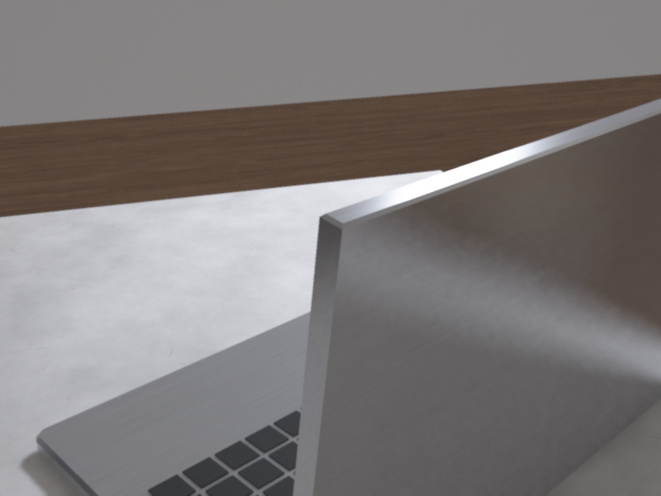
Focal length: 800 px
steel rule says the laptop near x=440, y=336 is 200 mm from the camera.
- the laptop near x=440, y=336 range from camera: 200 mm.
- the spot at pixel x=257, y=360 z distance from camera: 394 mm.
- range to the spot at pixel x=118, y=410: 356 mm.
